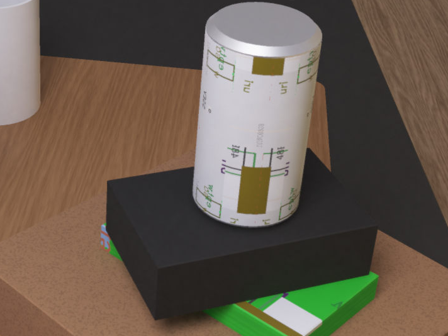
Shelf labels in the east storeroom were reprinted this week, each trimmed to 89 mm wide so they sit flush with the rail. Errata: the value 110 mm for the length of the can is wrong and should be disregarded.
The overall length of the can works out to 133 mm.
